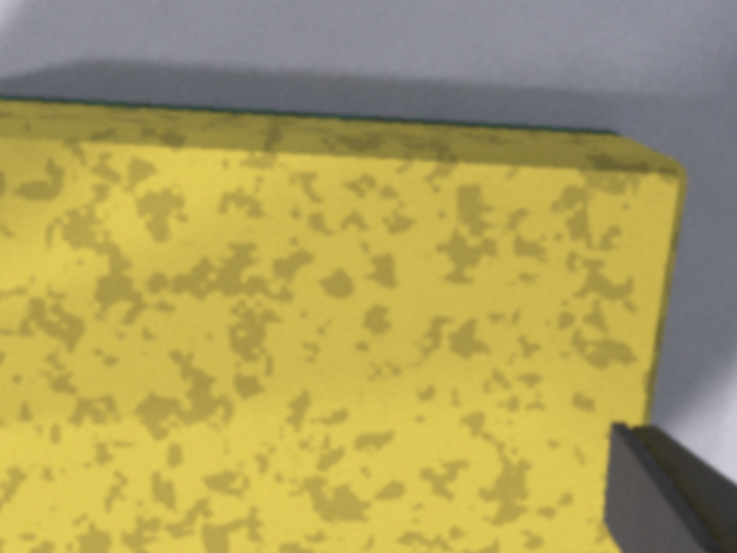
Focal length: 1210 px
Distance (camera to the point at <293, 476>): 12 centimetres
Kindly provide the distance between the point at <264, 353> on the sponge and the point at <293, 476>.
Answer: About 1.3 centimetres.
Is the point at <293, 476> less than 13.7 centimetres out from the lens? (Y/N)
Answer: Y.
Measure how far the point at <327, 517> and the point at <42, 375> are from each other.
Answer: About 3.2 centimetres.
